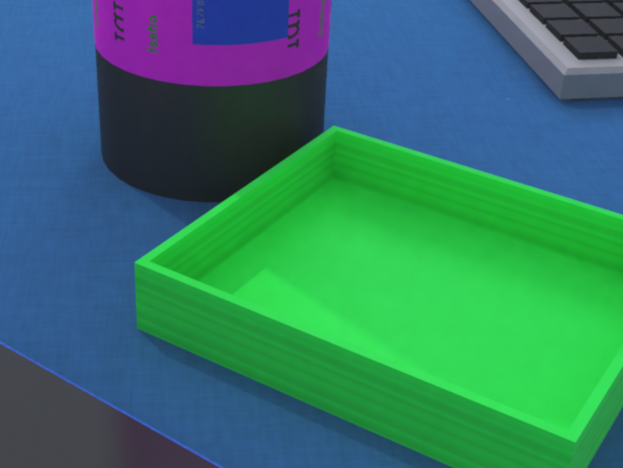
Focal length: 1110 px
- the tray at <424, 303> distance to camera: 30.3 cm.
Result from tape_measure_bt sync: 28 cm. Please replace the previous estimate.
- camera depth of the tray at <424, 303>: 28 cm.
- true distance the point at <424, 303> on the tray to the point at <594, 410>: 6.7 cm.
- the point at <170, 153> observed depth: 31.7 cm.
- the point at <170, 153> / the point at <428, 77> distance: 13 cm.
